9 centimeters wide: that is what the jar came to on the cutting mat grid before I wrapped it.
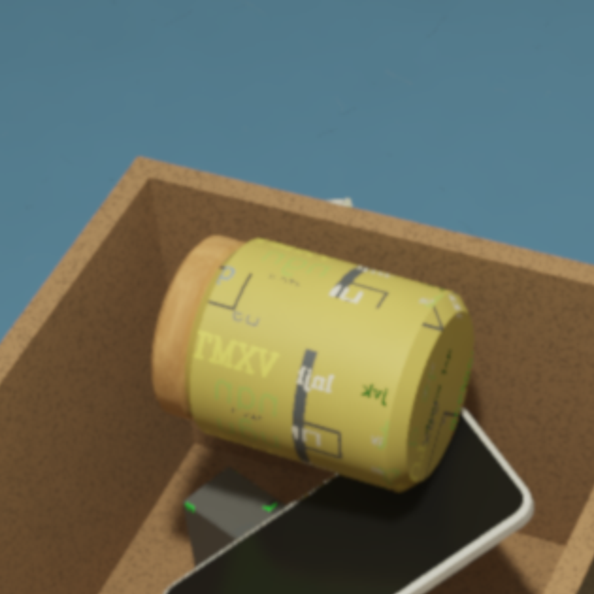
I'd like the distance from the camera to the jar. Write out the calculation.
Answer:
Physical size ≈ 9.0 cm (given)
Endpoints: (282, 454), (340, 261)
Size in pixels = √((340 − 282)² + (454 − 261)²) = 202 px
Focal length ≈ 2430 px
Depth = focal length × physical size / size in pixels = 2430 × 9.0 / 202 = 108.3 cm
